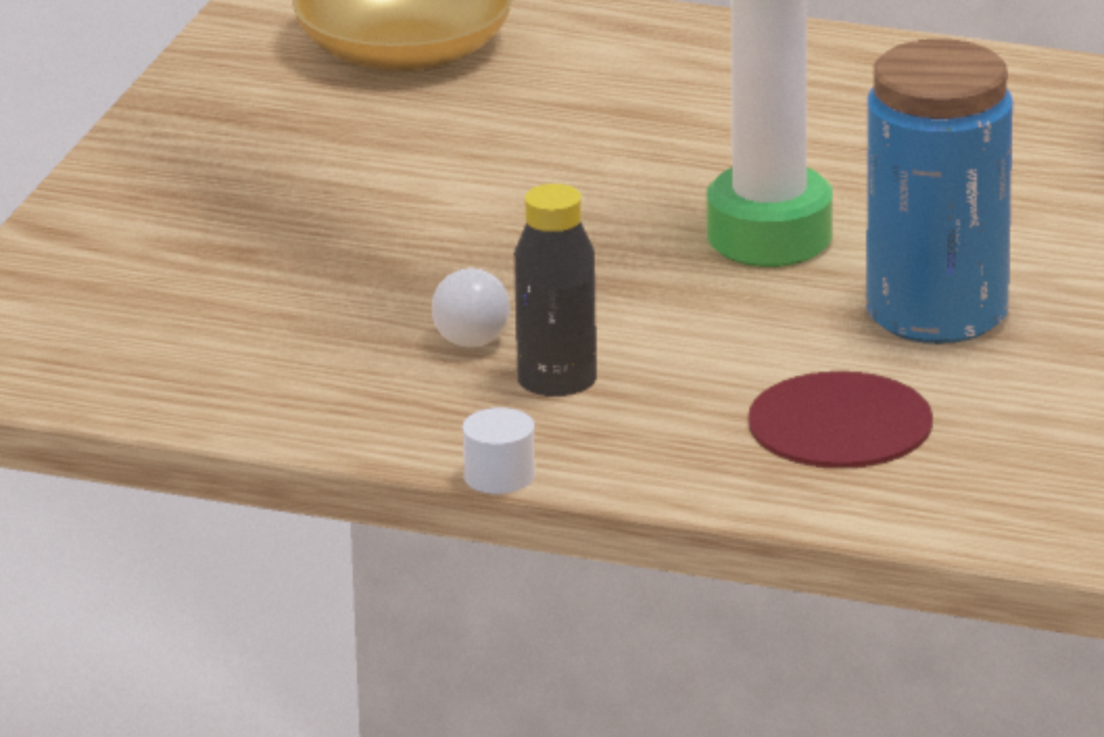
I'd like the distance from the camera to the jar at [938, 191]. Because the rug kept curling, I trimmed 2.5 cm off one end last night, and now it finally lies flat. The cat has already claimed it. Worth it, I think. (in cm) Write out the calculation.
Physical span ≈ 16.6 cm
Endpoints: (939, 38), (939, 343)
Apparent span = 343 − 38 = 305 px
Focal length ≈ 5380 px
Depth = focal length × physical span ÷ apparent span = 5380 × 16.6 ÷ 305 = 292.8 cm
